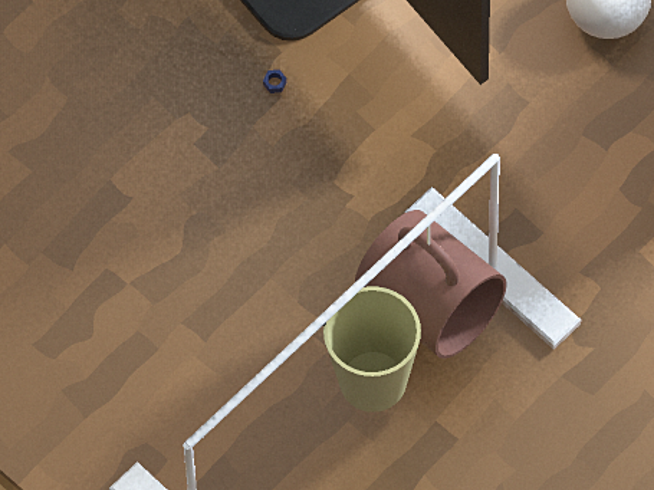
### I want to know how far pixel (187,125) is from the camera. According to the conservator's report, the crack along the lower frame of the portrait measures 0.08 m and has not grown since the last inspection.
4.84 m

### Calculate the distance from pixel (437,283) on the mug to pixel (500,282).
0.06 m

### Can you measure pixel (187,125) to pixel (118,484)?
0.31 m

